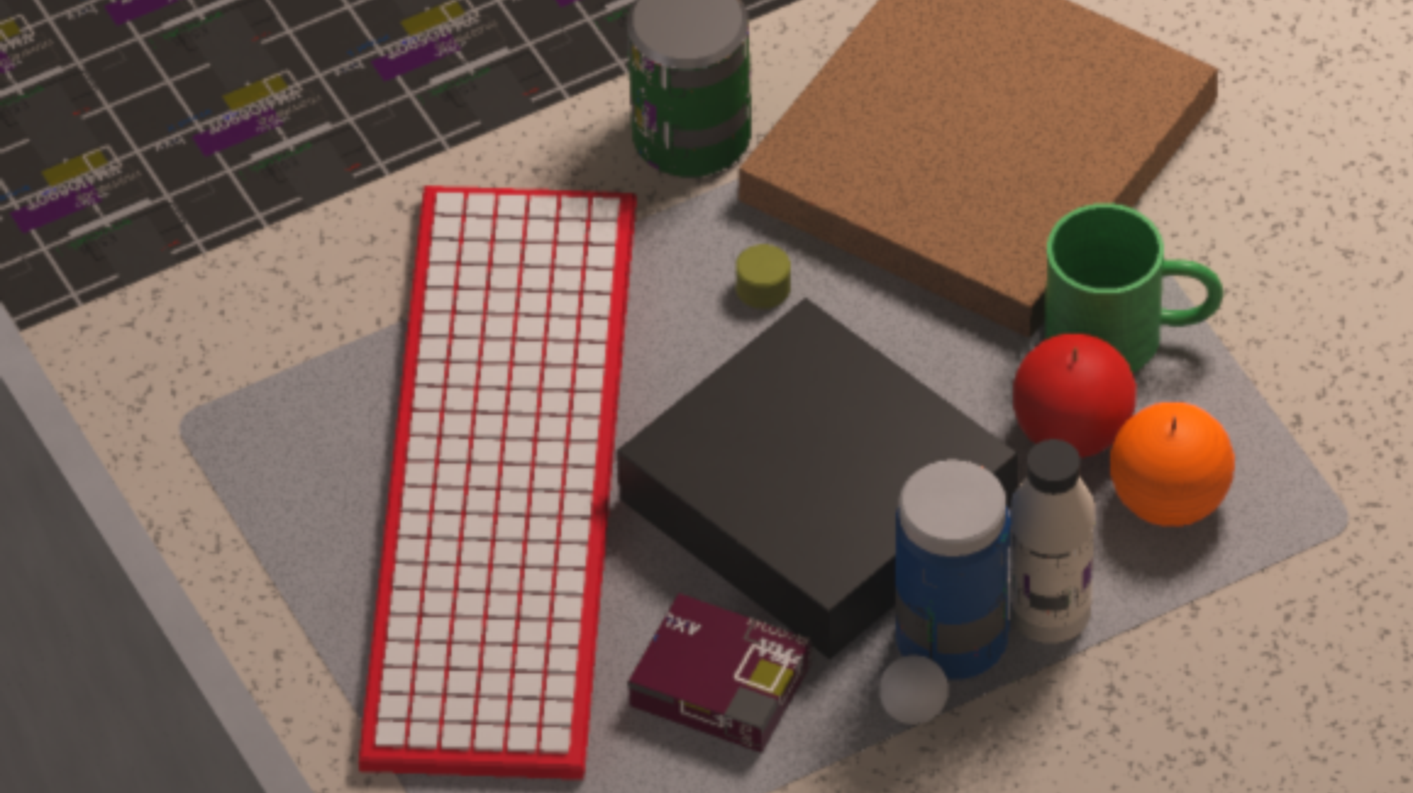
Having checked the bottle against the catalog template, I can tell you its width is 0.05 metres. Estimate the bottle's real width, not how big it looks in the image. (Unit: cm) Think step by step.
Real size ≈ 5.0 cm (as stated)
Answer: 5.0 cm
